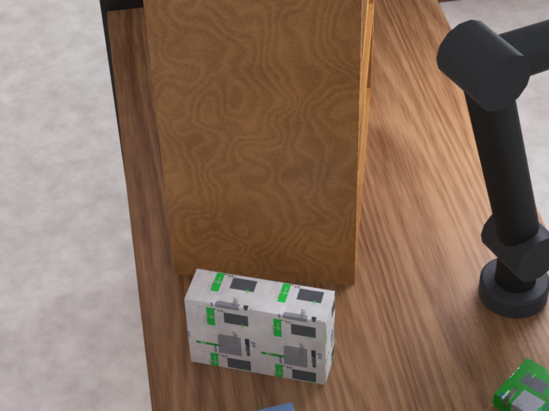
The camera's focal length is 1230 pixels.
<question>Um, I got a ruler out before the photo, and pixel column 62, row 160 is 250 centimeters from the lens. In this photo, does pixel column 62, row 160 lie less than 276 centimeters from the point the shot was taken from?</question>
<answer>Yes</answer>
